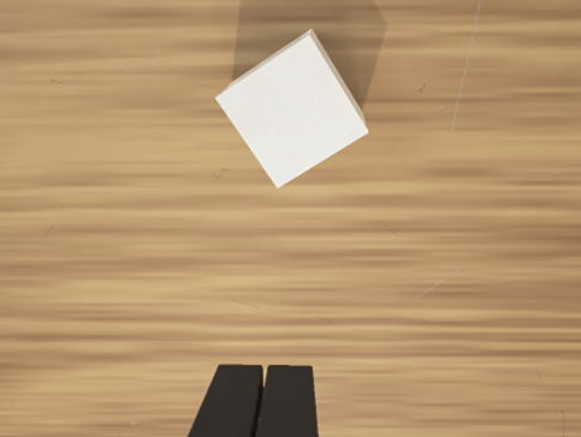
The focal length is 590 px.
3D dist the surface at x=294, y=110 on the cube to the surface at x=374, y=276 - 85 millimeters
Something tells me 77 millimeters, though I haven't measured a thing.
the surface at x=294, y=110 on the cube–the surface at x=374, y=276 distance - 85 millimeters
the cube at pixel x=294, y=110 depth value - 177 millimeters
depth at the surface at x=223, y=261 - 234 millimeters
